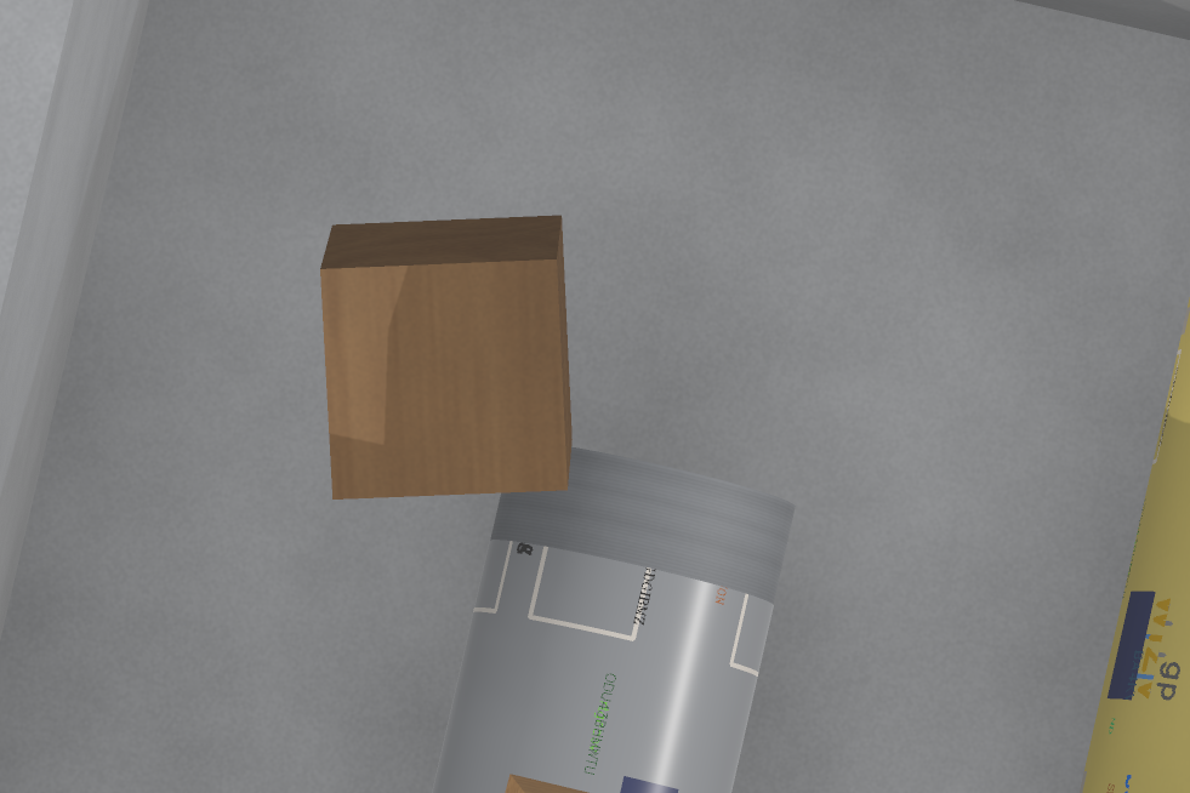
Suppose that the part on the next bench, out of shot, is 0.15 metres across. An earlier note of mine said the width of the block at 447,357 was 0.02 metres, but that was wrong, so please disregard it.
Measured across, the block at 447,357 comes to 0.03 metres.
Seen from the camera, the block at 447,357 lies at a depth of 1.04 metres.
